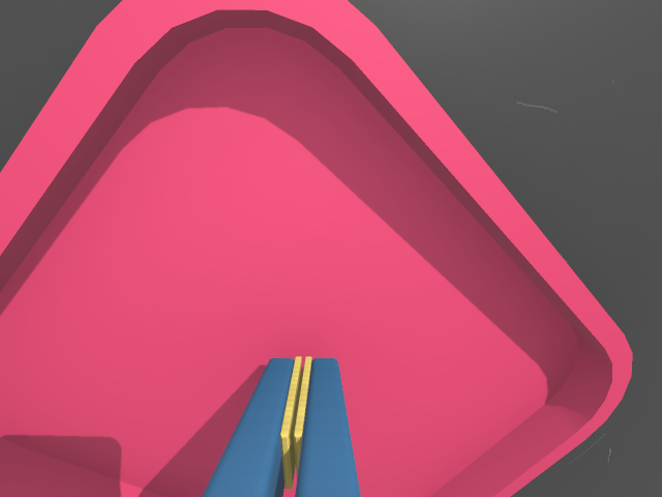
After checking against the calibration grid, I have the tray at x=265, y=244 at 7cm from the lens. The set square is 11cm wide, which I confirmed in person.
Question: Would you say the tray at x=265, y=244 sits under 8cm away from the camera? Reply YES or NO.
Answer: YES

